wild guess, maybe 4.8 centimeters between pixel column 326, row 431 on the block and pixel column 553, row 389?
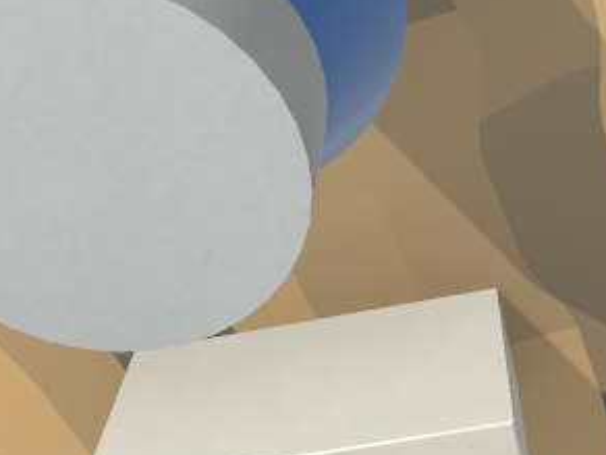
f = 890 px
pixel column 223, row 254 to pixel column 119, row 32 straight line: 1.8 centimeters
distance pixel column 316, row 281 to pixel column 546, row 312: 5.1 centimeters
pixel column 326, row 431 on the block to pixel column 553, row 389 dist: 6.4 centimeters
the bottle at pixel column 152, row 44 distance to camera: 5.7 centimeters
